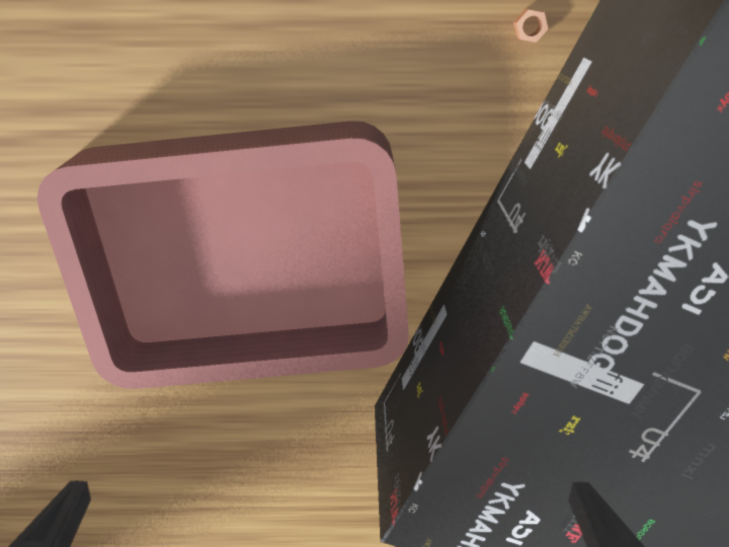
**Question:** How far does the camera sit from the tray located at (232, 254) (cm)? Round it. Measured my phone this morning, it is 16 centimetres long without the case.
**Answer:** around 26 centimetres

